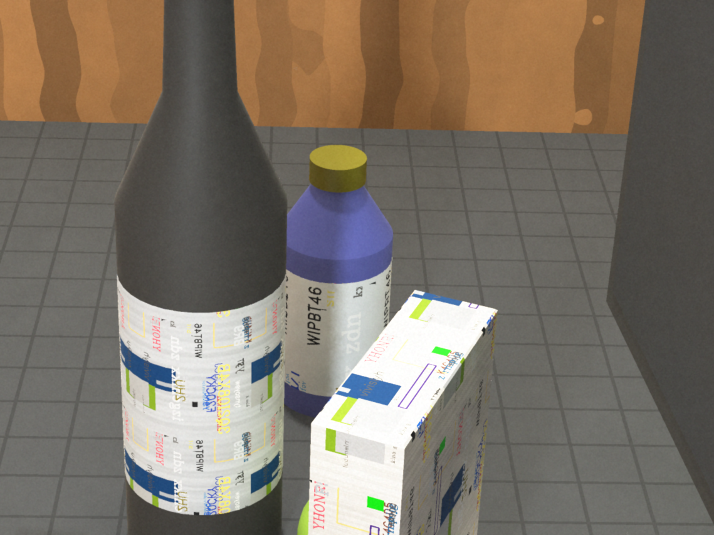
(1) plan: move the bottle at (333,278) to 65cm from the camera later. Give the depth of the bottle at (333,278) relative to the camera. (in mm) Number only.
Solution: 866
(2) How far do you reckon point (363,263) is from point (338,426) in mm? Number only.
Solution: 297
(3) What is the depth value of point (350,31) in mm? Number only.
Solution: 1200
